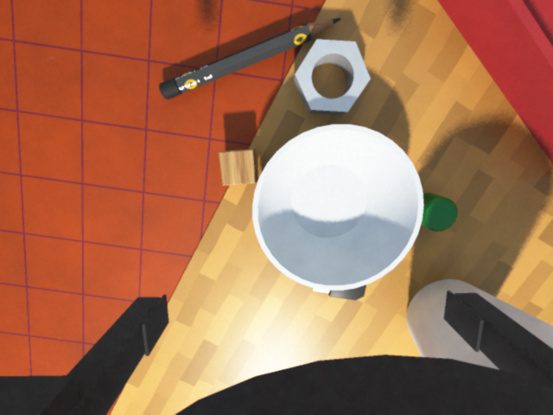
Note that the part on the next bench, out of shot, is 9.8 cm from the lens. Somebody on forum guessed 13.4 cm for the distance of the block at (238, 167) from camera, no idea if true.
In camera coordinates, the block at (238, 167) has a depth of 17.9 cm.
